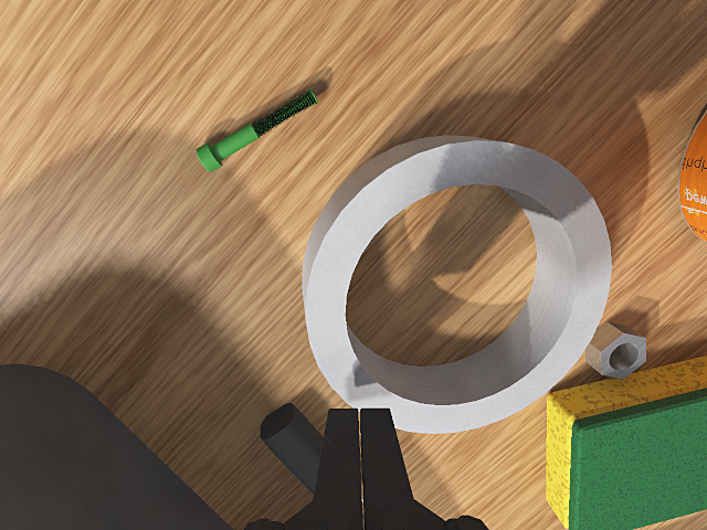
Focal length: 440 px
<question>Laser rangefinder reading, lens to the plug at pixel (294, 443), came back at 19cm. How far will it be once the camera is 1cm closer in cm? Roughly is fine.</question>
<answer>18</answer>
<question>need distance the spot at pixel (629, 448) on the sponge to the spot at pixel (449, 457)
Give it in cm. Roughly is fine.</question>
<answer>8</answer>
